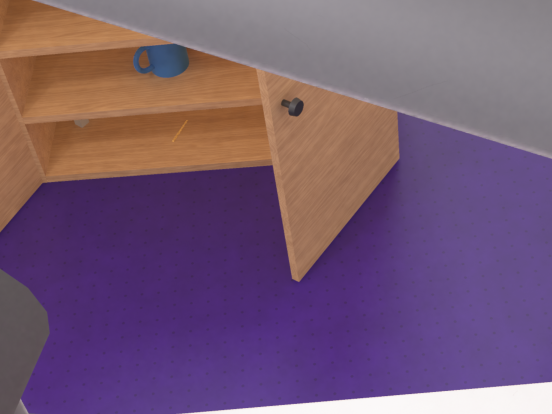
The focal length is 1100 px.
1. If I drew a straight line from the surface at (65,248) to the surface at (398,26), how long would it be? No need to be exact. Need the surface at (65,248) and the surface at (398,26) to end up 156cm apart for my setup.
178cm
